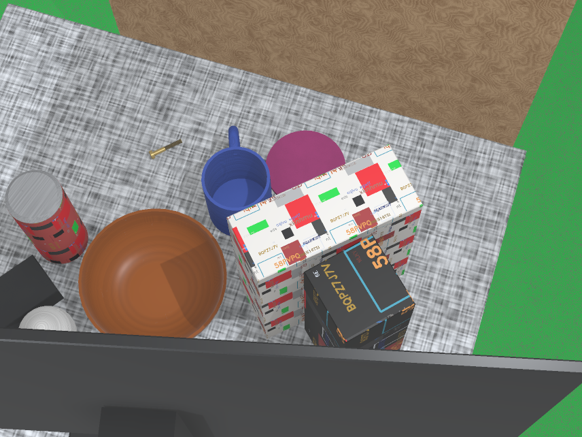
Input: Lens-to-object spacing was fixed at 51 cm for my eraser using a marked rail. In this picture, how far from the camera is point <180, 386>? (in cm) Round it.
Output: 72 cm from the camera.
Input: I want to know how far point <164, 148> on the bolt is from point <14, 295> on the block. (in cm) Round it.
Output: About 22 cm apart.
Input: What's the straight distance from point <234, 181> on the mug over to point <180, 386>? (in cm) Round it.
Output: It comes to 47 cm.
